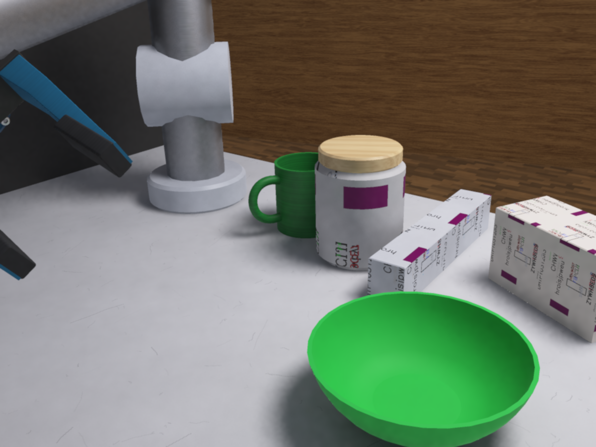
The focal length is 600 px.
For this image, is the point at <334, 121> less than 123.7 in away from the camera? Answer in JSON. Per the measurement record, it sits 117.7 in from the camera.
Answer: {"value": true}
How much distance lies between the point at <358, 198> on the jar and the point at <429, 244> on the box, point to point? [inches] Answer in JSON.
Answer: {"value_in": 2.8}
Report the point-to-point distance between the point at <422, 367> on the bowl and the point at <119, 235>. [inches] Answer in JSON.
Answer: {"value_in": 14.5}
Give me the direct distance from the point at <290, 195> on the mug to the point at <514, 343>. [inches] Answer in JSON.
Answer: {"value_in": 11.3}
